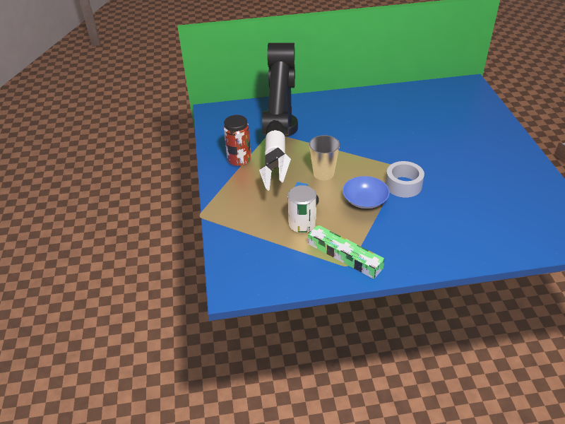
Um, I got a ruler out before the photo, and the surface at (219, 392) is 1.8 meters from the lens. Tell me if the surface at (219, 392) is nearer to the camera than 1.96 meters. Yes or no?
Yes.
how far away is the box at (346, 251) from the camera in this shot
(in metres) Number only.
1.28
